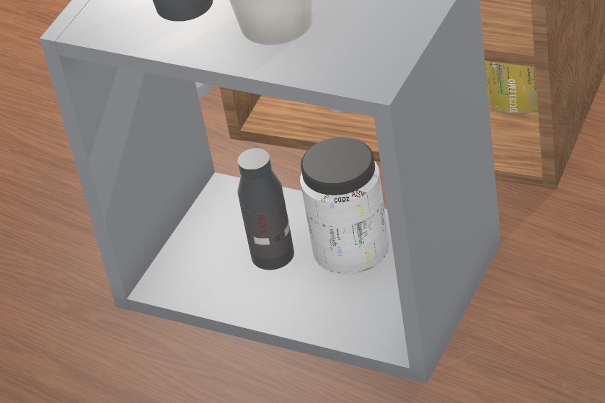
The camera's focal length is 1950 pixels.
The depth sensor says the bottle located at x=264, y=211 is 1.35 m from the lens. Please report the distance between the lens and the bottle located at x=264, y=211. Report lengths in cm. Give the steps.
Distance from the camera ≈ 135.0 cm (as stated)
So the depth is 135.0 cm.
